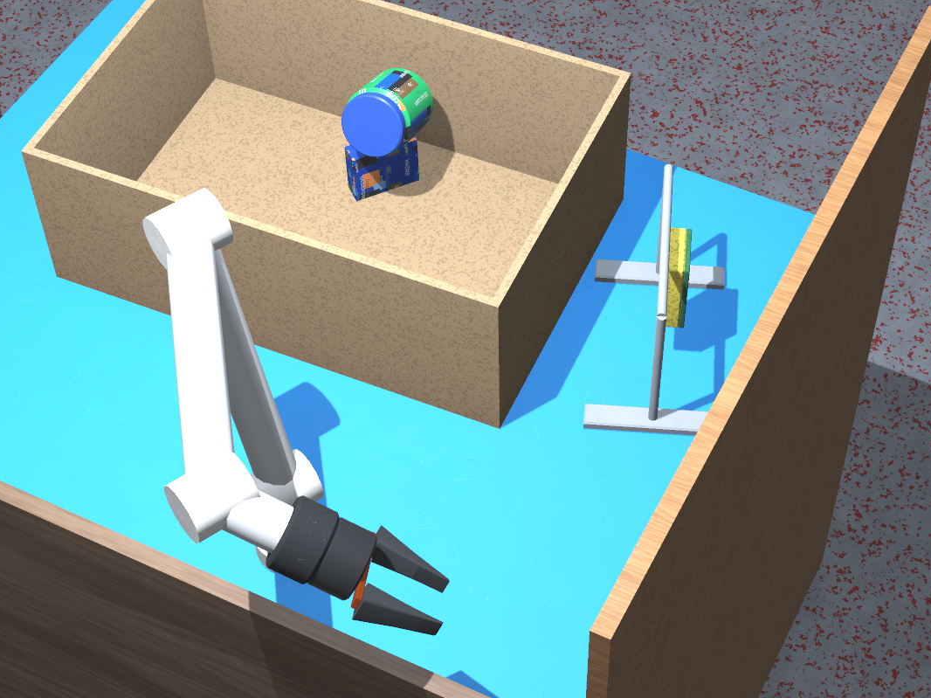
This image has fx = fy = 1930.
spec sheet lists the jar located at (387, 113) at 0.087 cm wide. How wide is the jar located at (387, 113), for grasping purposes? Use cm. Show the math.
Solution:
0.087 cm can't be right, so I'll go by the picture.
Depth ≈ 234.9 cm
Edge pixels: (363, 87), (411, 139)
Apparent size = √((411 - 363)² + (139 - 87)²) = 71 px
True size = depth · apparent size / focal length = 234.9 · 71 / 1930 = 8.6 cm
